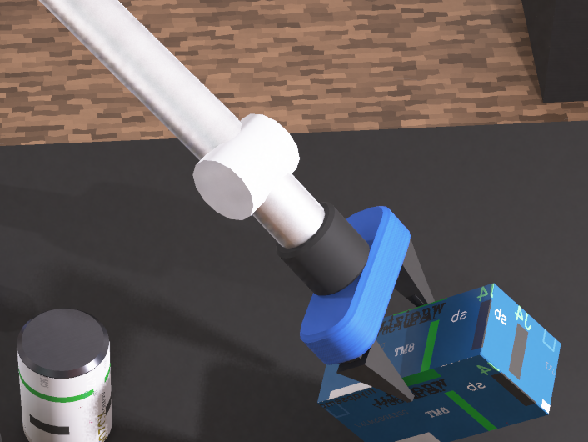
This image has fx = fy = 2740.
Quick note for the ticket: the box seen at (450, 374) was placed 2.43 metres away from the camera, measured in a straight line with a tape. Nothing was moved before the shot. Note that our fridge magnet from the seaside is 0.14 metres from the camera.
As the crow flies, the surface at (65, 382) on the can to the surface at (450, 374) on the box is 0.36 metres.
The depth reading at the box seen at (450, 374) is 2.43 metres.
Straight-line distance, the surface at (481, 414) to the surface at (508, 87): 1.85 metres.
